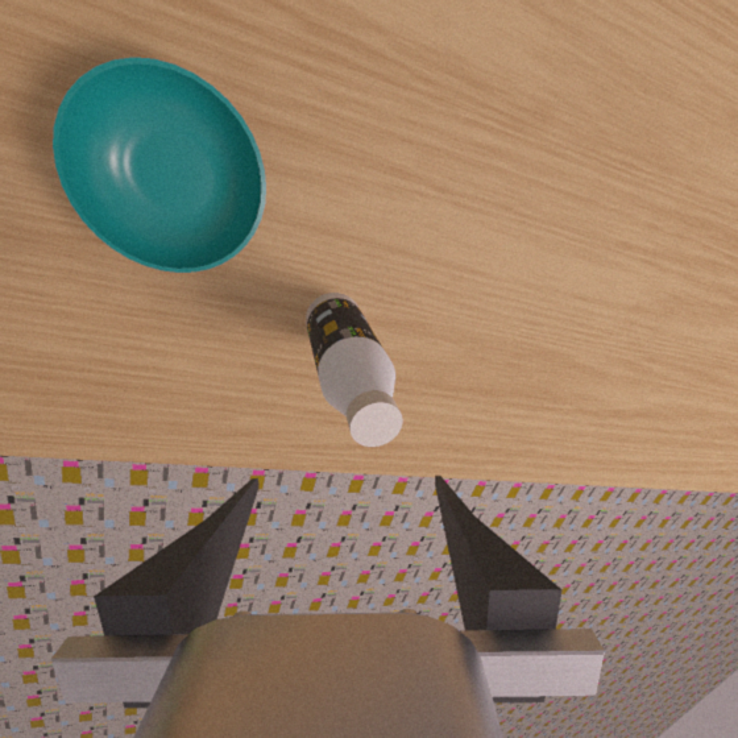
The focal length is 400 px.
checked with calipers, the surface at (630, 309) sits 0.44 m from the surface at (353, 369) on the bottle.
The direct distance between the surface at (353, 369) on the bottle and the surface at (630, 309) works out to 0.44 m.
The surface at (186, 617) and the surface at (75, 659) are 0.027 m apart.
